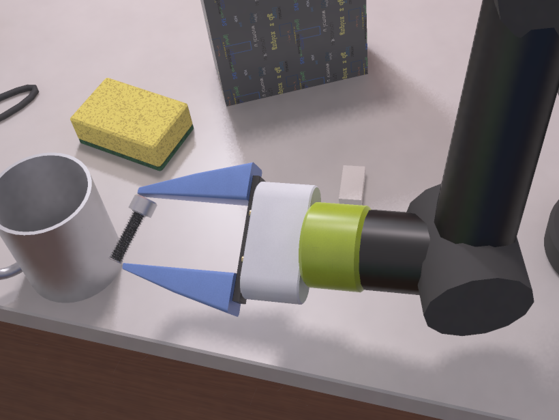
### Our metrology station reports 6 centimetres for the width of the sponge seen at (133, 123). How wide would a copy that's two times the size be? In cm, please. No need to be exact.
12 centimetres

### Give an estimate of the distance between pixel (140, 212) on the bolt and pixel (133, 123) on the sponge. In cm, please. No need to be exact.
17 centimetres

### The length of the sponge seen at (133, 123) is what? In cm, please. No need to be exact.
9 centimetres

